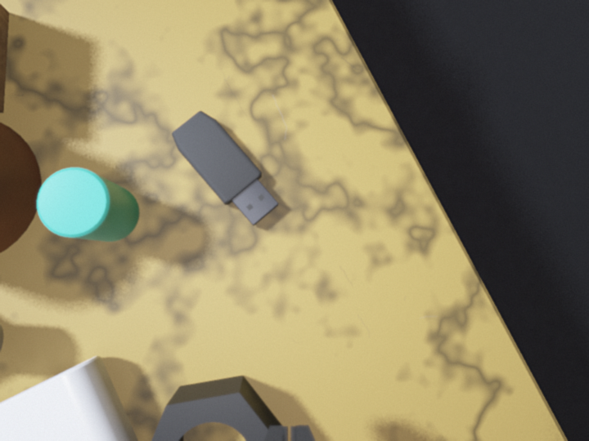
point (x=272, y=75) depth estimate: 16 cm
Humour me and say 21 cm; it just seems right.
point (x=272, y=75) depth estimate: 16 cm
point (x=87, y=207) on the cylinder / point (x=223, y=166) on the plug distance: 4.7 cm
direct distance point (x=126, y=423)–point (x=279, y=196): 9.2 cm
